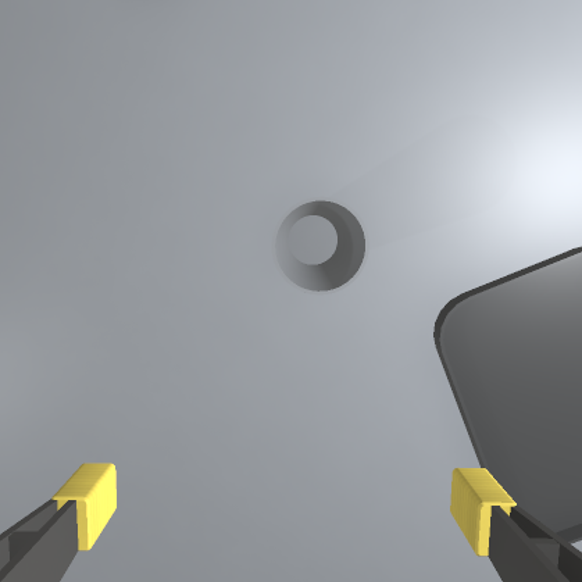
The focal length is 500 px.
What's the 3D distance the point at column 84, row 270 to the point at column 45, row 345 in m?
approx. 0.09 meters
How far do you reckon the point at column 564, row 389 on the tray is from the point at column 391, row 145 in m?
approx. 0.308 meters
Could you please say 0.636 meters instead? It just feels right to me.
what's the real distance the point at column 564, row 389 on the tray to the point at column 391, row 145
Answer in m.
approx. 0.308 meters
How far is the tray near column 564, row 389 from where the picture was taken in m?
approx. 0.522 meters
